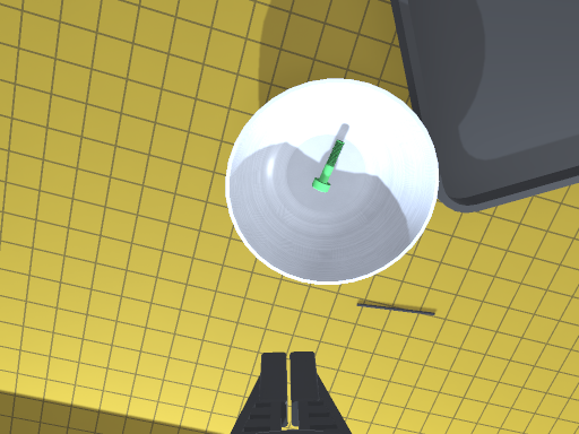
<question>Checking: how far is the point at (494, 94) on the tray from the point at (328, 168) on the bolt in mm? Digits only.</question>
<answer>154</answer>
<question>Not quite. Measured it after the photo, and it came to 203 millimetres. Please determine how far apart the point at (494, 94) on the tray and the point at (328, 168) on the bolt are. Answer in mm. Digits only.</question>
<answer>203</answer>
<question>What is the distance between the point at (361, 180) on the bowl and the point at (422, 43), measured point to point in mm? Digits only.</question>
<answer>162</answer>
